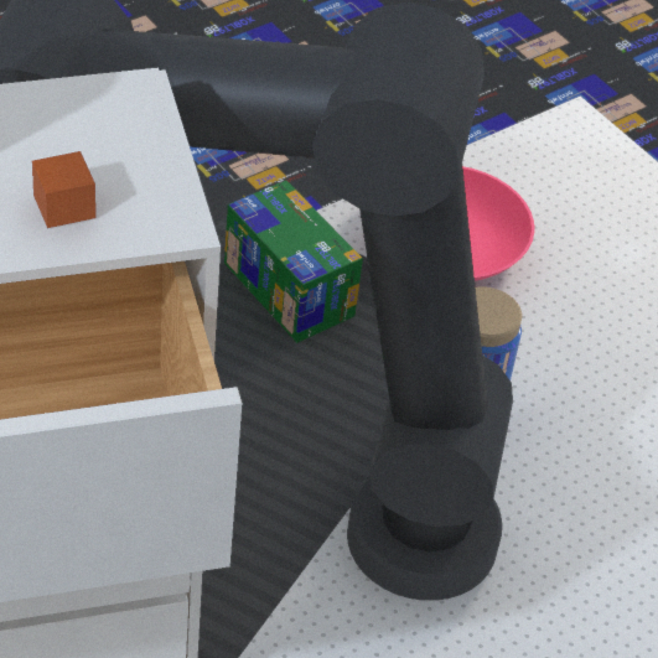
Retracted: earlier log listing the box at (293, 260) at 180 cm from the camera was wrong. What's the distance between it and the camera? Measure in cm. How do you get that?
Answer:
Real size ≈ 9.8 cm
Edge pixels: (254, 294), (330, 225)
Size in the image = √((330 - 254)² + (294 - 225)²) = 103 px
Focal length ≈ 1870 px
Depth = focal length · real size / size in the image = 1870 · 9.8 / 103 = 177.9 cm
